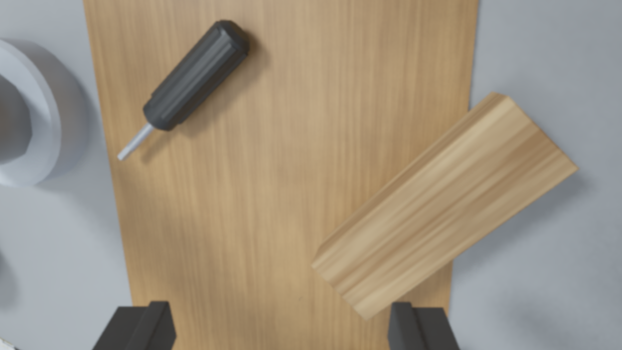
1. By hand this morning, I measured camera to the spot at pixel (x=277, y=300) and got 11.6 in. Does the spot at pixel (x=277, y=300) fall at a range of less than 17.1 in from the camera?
Yep
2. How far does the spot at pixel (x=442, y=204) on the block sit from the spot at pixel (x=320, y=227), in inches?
Roughly 3.7 in
